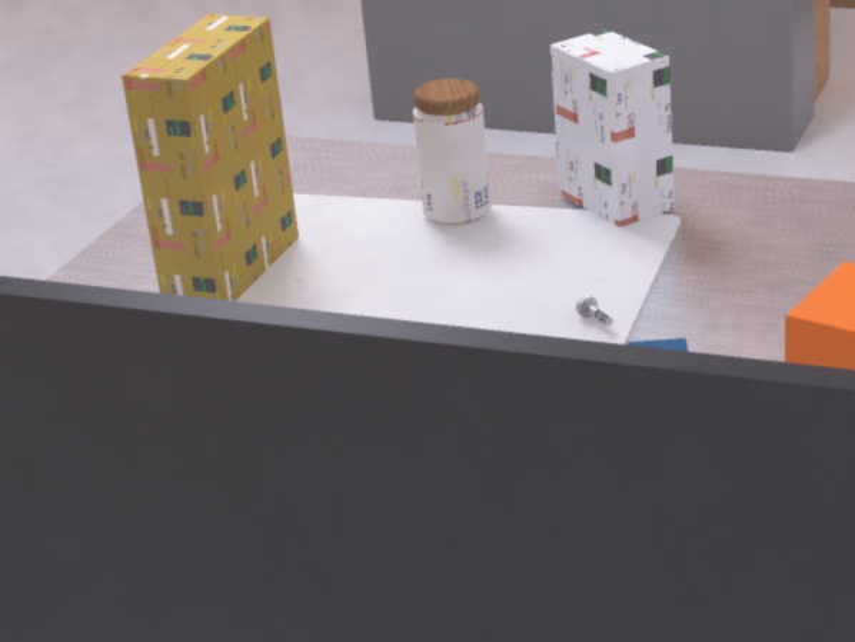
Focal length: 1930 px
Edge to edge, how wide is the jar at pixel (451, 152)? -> Something like 0.06 meters.
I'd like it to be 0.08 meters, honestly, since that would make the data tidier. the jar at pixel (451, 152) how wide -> Roughly 0.06 meters.
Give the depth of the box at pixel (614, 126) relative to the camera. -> Approximately 1.75 meters.
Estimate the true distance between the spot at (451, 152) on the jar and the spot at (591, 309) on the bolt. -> Somewhere around 0.25 meters.
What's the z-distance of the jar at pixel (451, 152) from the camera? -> Its depth is about 1.78 meters.
